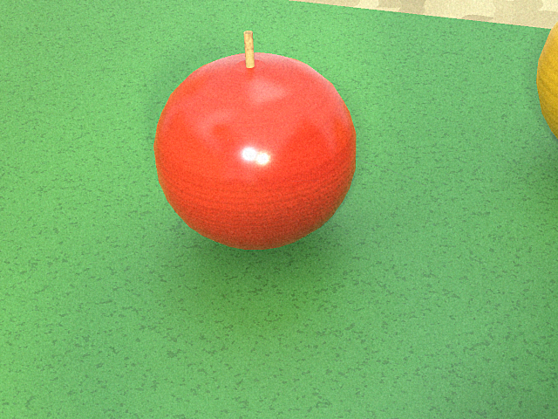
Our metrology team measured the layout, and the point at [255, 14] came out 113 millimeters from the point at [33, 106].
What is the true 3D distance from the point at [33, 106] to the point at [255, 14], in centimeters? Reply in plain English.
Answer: You said it's 11.3 centimeters.
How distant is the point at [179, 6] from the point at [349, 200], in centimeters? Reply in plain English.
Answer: Straight line: 17.5 centimeters.
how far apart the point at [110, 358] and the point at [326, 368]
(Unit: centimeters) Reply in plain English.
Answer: 5.5 centimeters
